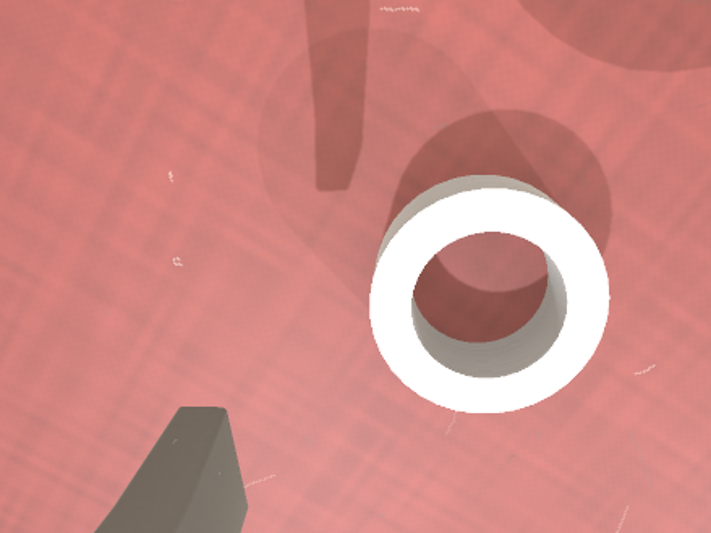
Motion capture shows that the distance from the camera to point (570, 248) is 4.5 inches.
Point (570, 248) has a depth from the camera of 4.5 inches.
